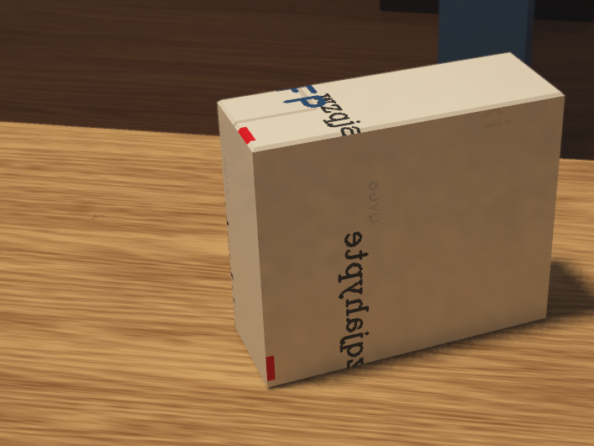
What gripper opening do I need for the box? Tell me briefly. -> 88 mm wide.
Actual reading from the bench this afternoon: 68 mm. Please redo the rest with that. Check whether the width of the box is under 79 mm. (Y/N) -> Y
